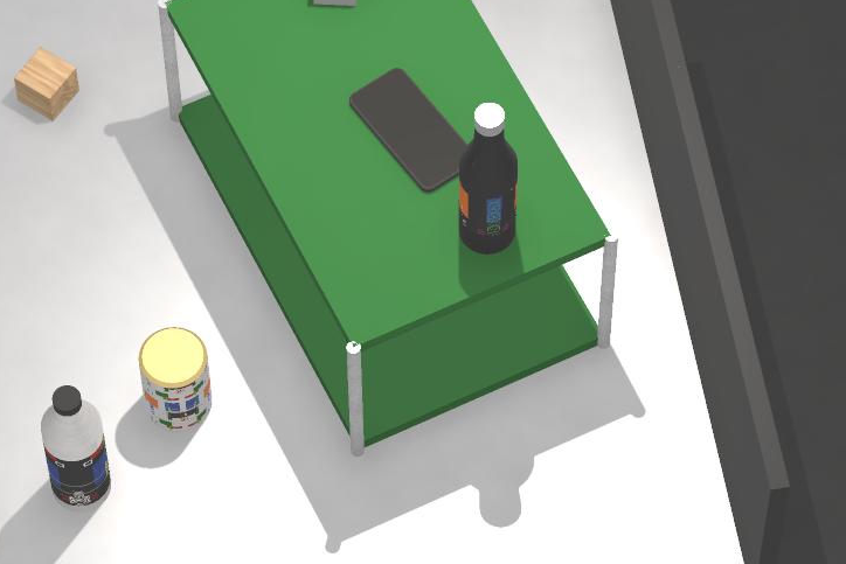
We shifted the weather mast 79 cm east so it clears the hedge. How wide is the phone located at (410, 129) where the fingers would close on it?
7 cm.

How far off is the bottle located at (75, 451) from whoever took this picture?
426 cm.

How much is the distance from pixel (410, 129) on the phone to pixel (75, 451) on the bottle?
49 cm.

